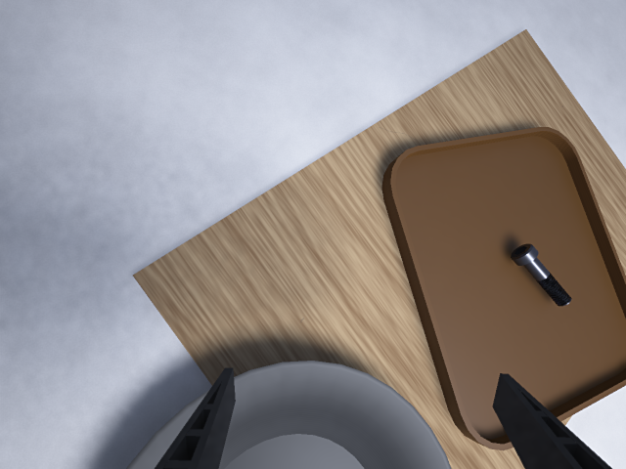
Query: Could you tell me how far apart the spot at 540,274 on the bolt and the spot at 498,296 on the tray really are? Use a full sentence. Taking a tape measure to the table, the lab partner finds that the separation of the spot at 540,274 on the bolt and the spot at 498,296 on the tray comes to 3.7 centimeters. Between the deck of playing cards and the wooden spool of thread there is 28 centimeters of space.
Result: The 3D distance between the spot at 540,274 on the bolt and the spot at 498,296 on the tray comes to 3.7 centimeters.
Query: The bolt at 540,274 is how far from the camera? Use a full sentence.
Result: The z-distance from the camera to the bolt at 540,274 is 28.3 centimeters.
